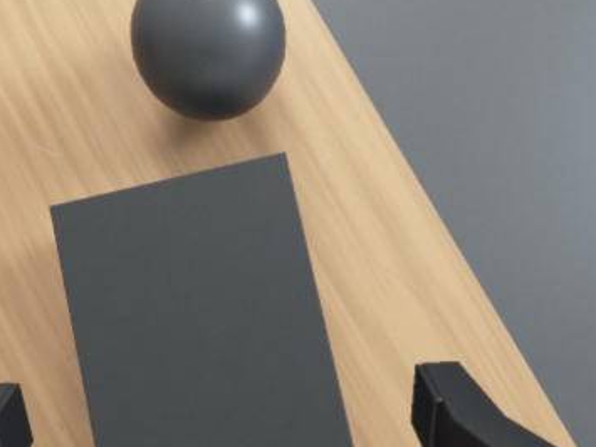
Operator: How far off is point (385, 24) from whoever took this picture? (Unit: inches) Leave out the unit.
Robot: 11
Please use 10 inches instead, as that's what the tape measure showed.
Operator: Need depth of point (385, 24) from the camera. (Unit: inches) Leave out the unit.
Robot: 10
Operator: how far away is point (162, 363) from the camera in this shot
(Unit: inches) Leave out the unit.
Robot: 7
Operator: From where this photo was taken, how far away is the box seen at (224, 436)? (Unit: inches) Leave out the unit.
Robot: 7
